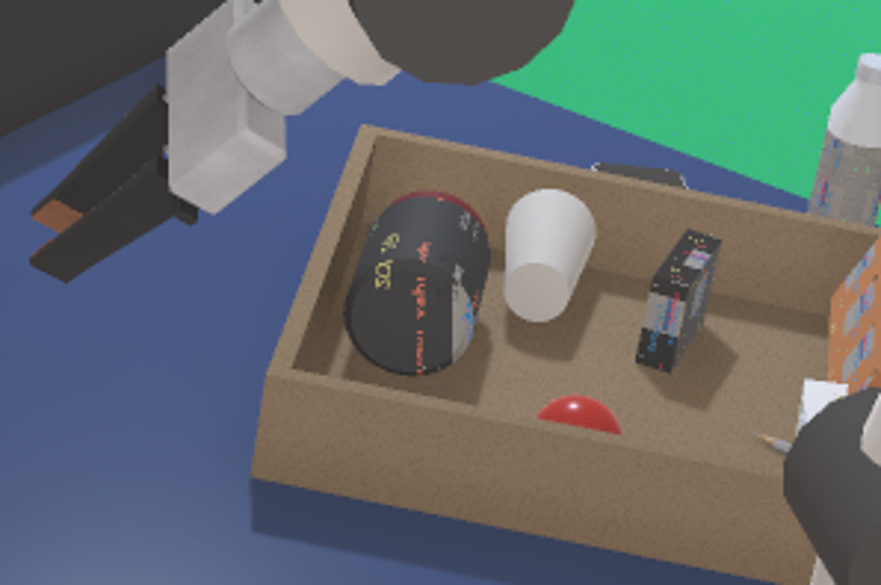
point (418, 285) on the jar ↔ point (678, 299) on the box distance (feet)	0.6
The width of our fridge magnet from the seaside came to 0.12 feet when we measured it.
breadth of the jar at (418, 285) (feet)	0.3
